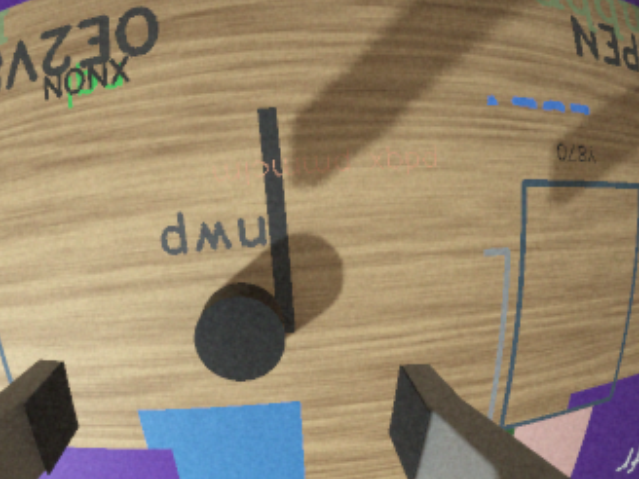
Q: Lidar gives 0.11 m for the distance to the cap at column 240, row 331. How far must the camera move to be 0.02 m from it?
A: 0.09 m
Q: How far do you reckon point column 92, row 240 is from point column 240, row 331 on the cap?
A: roughly 0.055 m
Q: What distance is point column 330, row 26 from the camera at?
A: roughly 0.115 m
